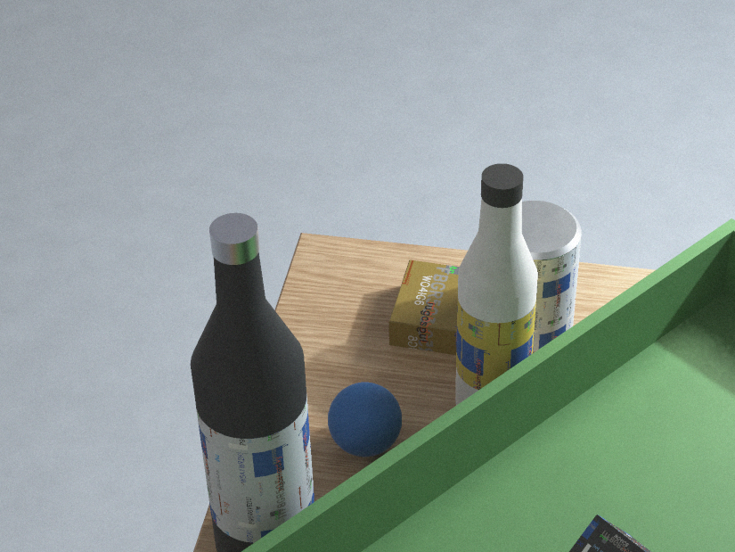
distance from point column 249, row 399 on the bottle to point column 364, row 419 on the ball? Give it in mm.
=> 188
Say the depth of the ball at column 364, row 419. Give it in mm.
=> 1184
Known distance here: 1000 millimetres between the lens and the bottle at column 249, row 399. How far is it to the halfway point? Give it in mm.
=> 500
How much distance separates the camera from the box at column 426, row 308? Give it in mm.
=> 1289
